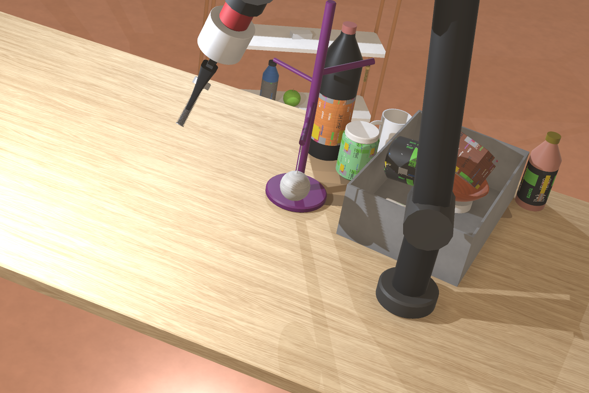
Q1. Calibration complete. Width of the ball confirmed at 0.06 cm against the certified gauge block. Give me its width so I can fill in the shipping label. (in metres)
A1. About 0.06 m, going by the photo. Is 0.06 cm a typo?

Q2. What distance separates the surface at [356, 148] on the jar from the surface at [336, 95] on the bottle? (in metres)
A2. Approximately 0.12 m.

